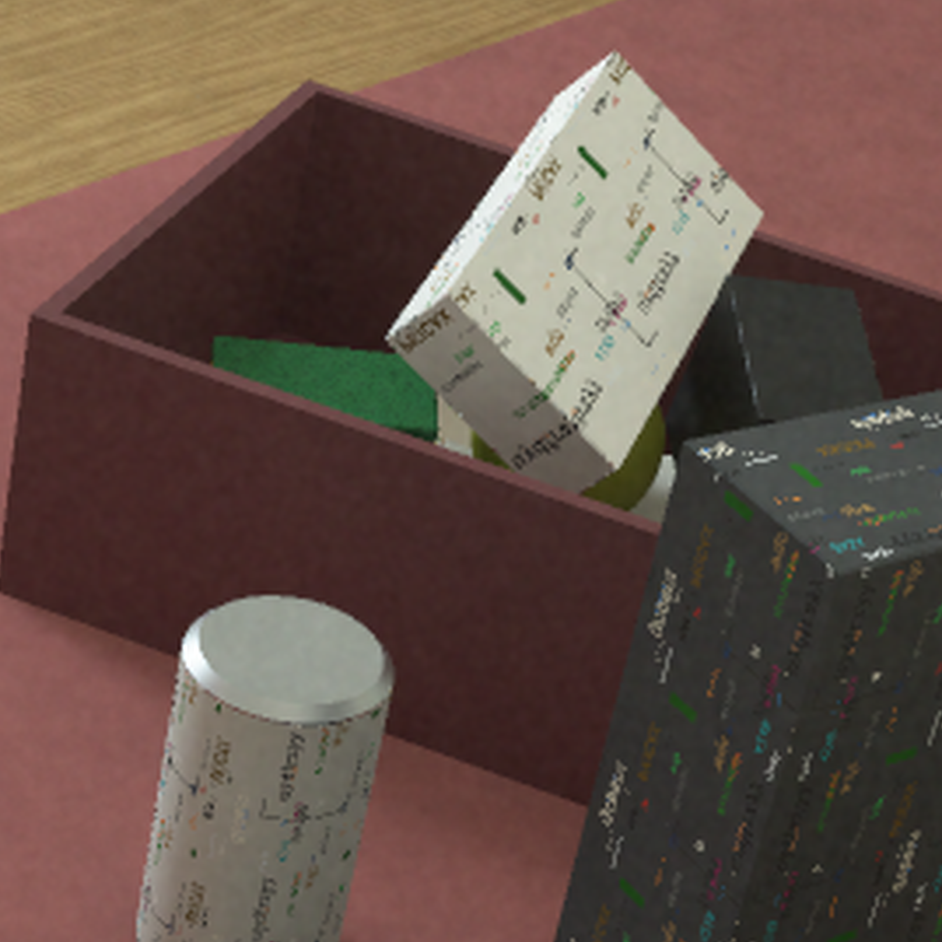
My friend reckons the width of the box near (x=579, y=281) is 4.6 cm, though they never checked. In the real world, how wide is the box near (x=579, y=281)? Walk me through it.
Distance ≈ 114.0 cm
Edges: (483, 204), (683, 346)
Size in the image = √((683 - 483)² + (346 - 204)²) = 245 px
Focal length ≈ 3040 px
True size = distance × size in the image / focal length = 114.0 × 245 / 3040 = 9.2 cm
